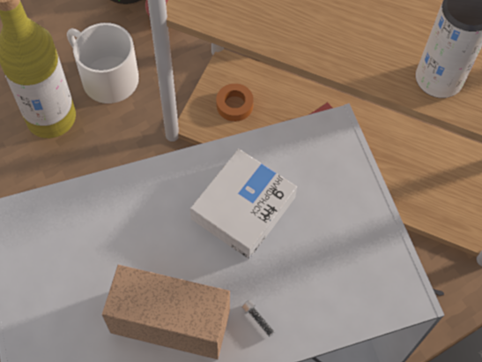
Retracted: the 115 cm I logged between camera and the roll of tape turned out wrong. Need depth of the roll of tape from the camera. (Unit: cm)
121
